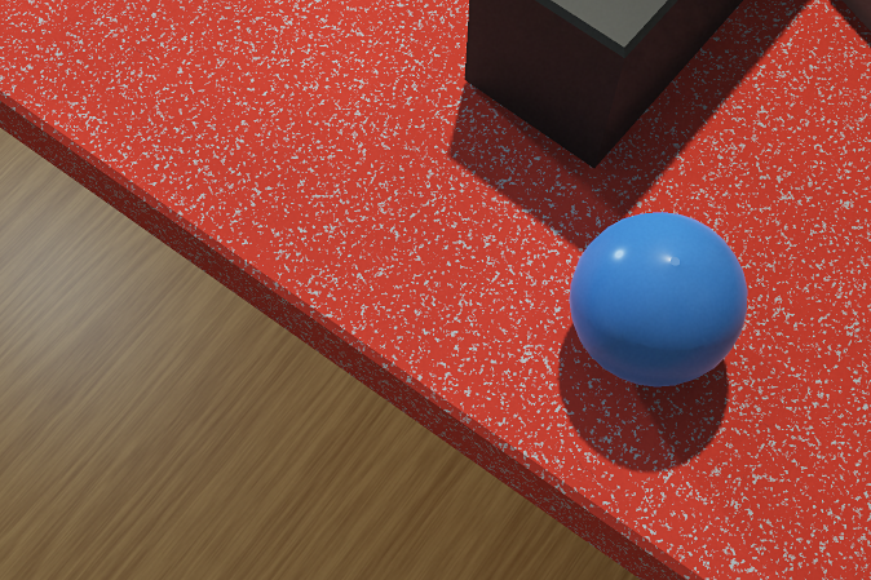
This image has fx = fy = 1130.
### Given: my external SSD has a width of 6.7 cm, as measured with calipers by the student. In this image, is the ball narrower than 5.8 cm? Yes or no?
Yes.

